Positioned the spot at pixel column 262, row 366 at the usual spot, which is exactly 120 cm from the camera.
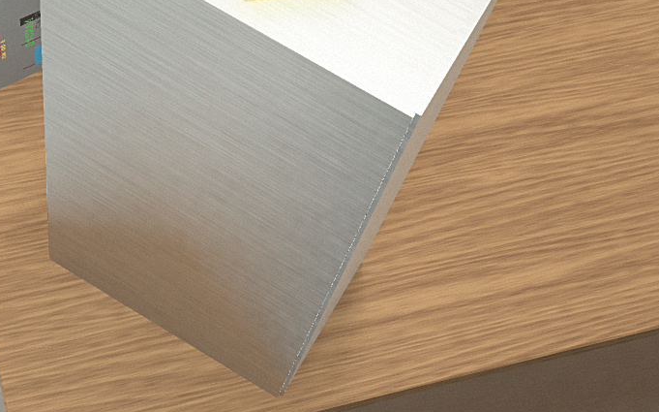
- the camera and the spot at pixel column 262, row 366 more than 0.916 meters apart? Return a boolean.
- true
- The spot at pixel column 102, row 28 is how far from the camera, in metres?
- 0.848 meters
